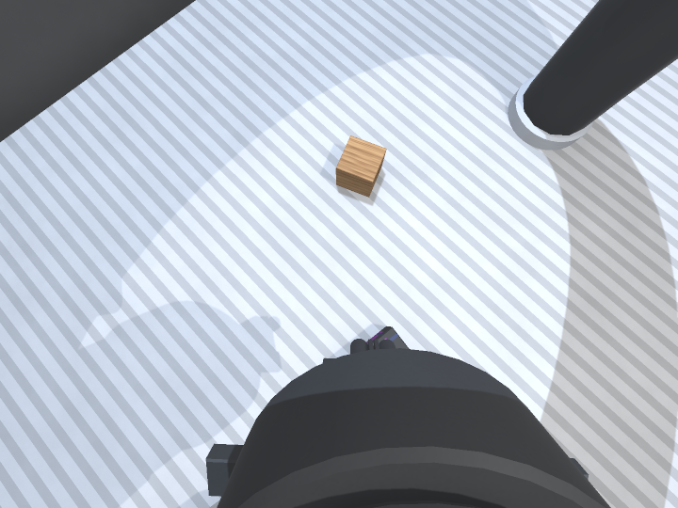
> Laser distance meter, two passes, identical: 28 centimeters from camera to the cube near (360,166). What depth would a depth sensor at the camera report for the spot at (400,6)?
~36.3 centimeters
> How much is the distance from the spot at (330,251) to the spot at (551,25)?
~37 centimeters
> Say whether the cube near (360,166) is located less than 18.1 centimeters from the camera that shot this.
no
